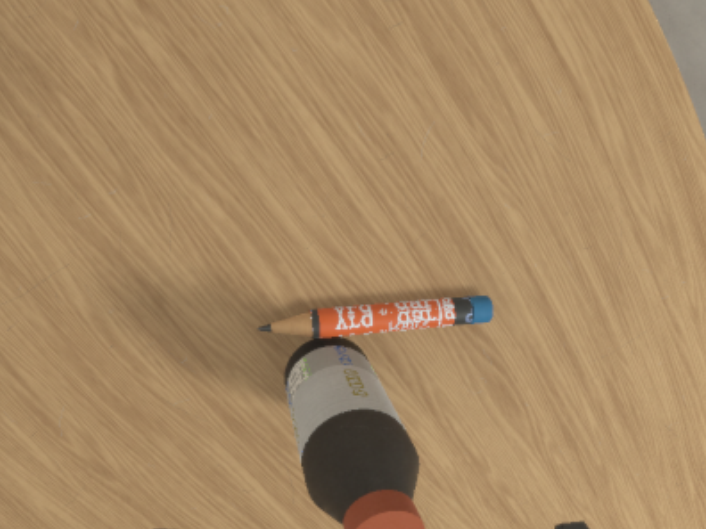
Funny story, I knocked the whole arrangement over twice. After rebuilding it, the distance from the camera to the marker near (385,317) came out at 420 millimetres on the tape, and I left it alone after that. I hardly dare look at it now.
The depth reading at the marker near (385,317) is 420 millimetres.
